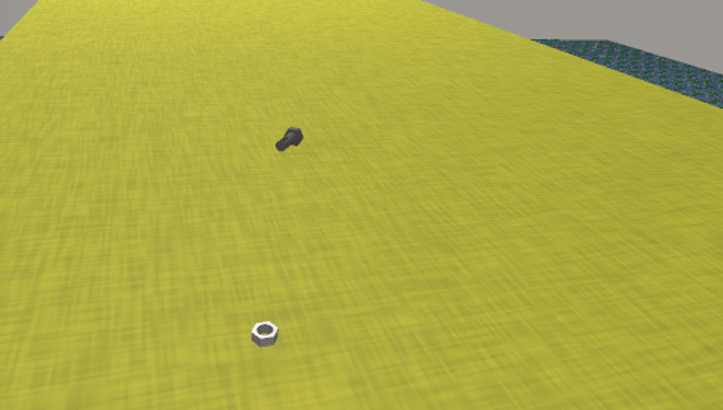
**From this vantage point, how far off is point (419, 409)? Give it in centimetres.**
19 centimeters

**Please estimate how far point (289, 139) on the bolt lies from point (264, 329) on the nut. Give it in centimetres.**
20 centimeters

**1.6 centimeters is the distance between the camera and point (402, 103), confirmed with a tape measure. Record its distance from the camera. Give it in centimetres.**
1.6 centimeters can't be right. It looks like about 52 centimeters.

